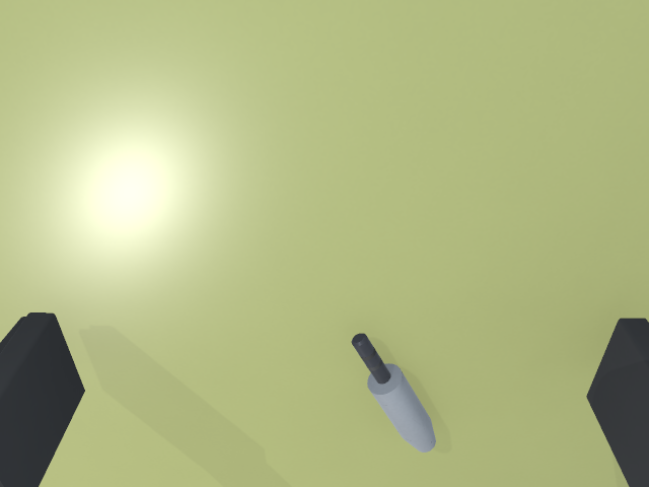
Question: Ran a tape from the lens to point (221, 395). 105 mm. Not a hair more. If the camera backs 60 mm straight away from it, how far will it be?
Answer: That comes to 165 mm.

